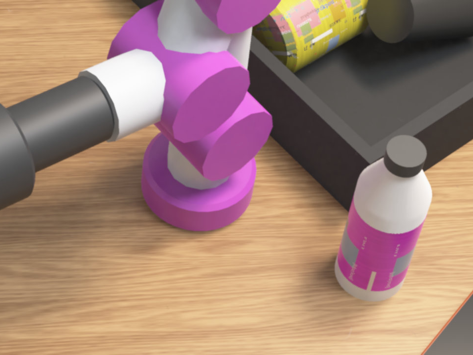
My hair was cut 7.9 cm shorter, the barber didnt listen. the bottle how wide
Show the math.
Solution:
Depth ≈ 123.8 cm
Endpoints: (350, 206), (421, 229)
Size in pixels = sqrt((421 - 350)^2 + (229 - 206)^2) = 75 px
Focal length ≈ 1620 px
True size = depth * size in pixels / focal length = 123.8 * 75 / 1620 = 5.7 cm
